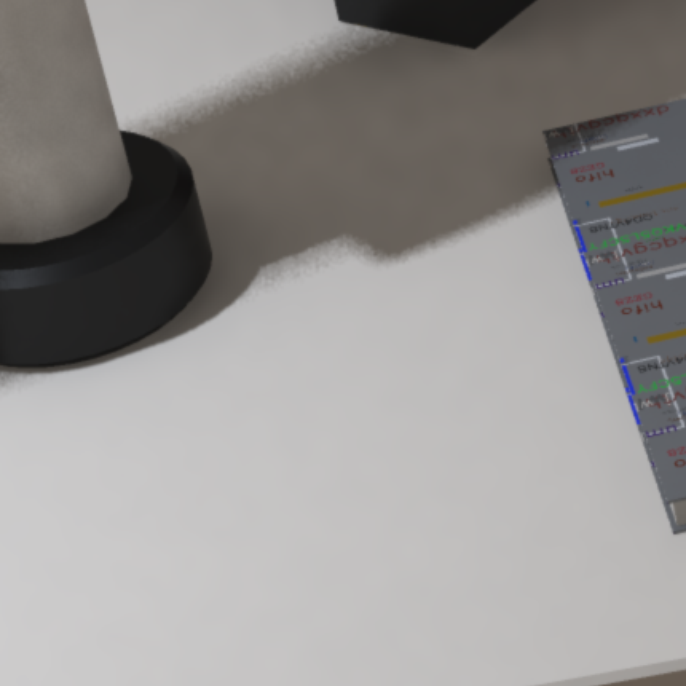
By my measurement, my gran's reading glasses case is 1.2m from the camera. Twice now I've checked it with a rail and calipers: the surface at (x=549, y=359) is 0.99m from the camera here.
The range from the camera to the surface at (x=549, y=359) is 0.99m.
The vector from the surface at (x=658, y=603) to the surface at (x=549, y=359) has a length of 0.126m.
